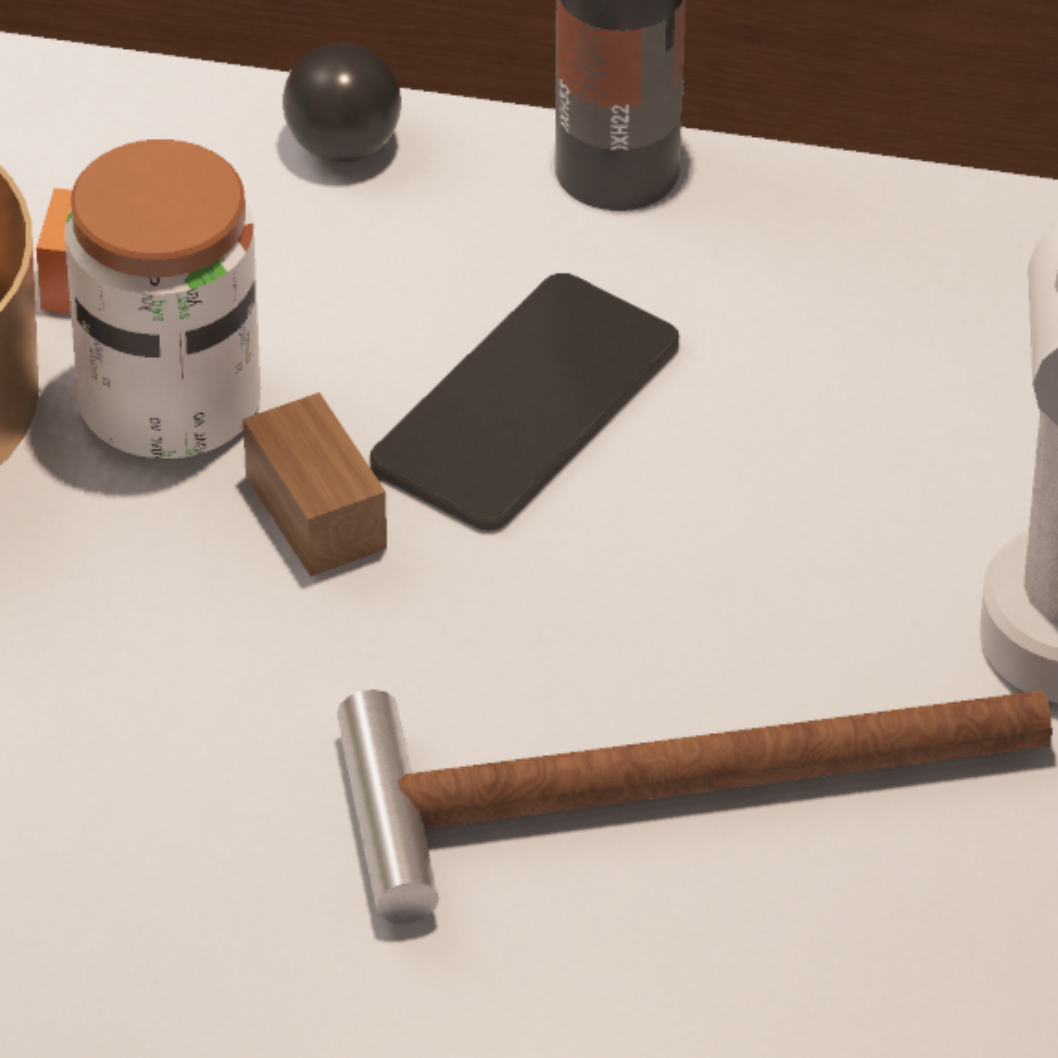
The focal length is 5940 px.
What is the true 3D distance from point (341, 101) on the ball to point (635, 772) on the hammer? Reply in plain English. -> Between point (341, 101) on the ball and point (635, 772) on the hammer, the distance is 0.42 m.
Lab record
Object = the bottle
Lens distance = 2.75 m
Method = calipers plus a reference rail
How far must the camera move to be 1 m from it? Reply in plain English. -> That comes to 1.75 m.
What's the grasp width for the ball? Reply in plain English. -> In reality, the ball is 0.06 m wide.
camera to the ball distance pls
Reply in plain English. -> Relative to the camera, the ball sits at a depth of 2.82 m.
